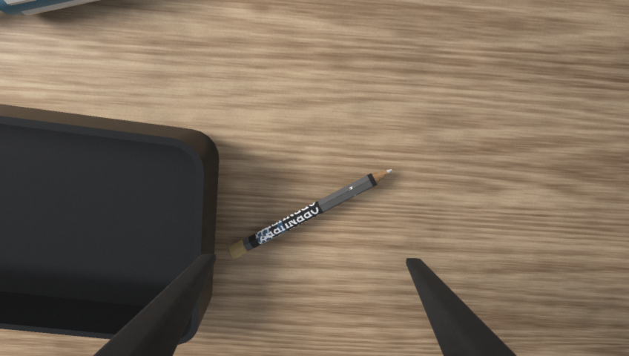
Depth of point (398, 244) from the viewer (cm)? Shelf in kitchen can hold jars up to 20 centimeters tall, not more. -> 21.9 centimeters
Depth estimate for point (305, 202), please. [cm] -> 21 centimeters
